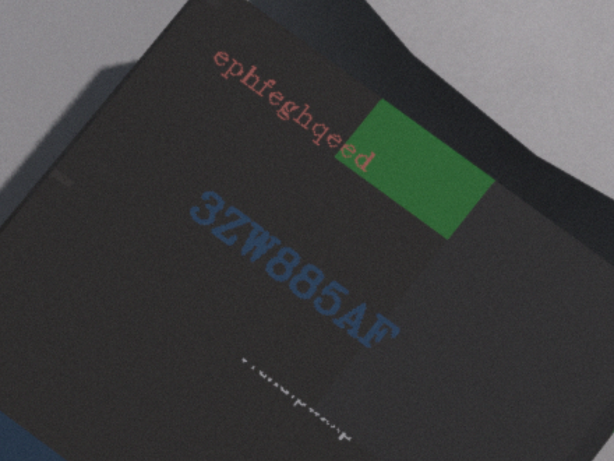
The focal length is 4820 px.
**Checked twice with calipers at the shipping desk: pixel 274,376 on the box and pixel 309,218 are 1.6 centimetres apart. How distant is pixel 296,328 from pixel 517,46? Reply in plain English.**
4 centimetres

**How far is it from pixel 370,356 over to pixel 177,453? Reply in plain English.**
It comes to 2 centimetres.

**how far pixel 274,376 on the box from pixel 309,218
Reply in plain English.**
I get 1.6 centimetres.

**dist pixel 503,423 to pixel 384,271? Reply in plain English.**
1.8 centimetres

